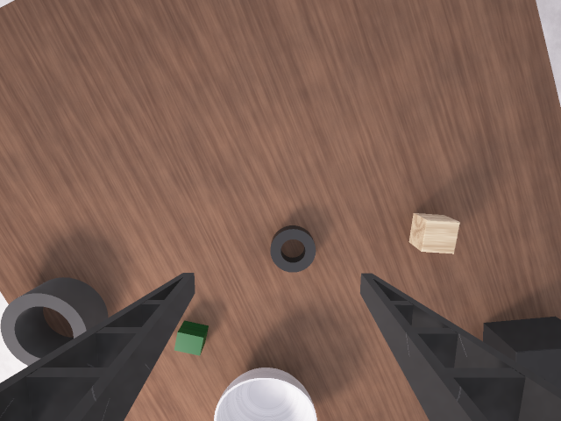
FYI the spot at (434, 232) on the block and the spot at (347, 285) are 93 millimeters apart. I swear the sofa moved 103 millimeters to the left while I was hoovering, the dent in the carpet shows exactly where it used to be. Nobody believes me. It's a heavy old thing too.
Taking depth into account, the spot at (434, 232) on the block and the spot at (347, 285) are 93 millimeters apart.
